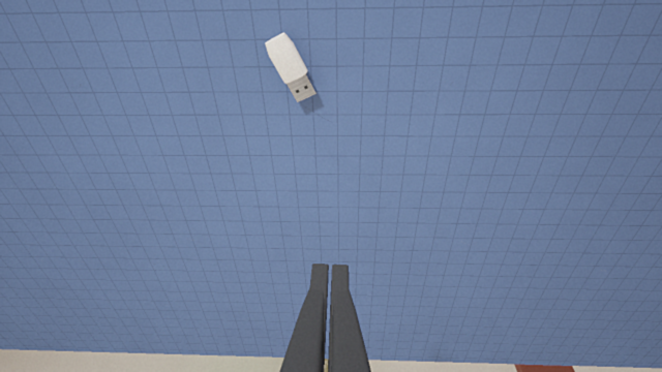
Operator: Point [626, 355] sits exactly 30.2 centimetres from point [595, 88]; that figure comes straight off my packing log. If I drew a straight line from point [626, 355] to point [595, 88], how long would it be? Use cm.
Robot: That's given as 30.2 centimetres.
